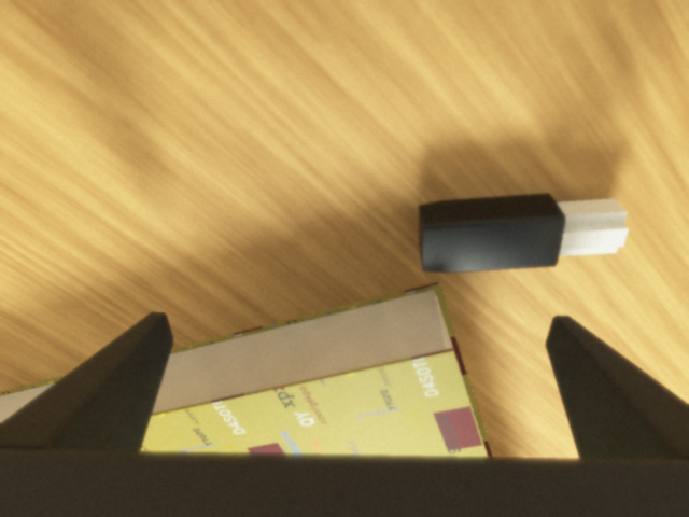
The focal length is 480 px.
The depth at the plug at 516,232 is 113 mm.
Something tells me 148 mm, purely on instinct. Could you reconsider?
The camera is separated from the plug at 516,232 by 113 mm.
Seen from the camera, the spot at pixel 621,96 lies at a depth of 107 mm.
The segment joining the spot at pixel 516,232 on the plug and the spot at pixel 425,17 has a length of 51 mm.
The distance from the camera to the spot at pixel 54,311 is 151 mm.
